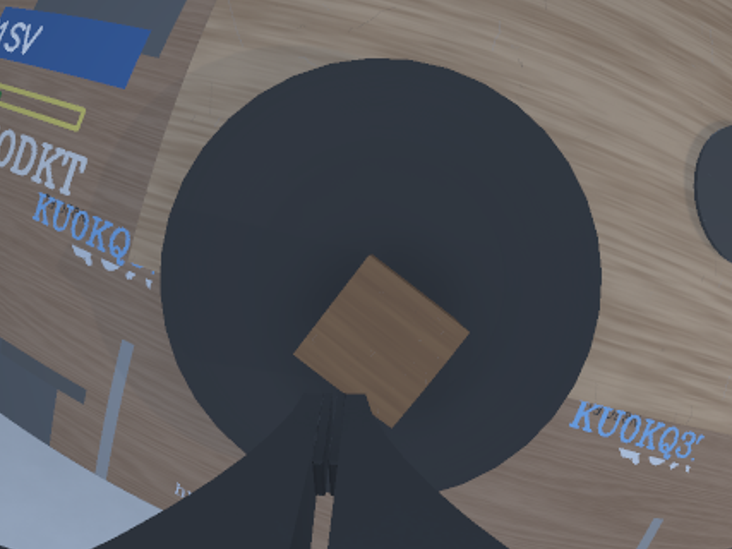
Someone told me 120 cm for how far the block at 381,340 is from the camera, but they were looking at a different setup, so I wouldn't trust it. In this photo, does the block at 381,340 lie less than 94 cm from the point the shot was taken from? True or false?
true

